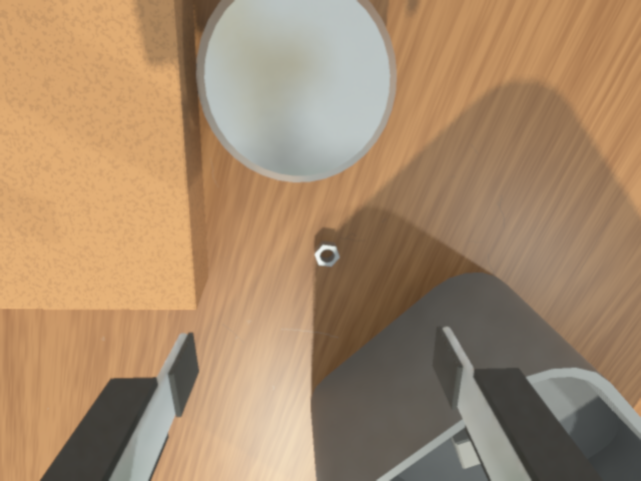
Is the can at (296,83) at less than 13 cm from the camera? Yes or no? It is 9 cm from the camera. yes
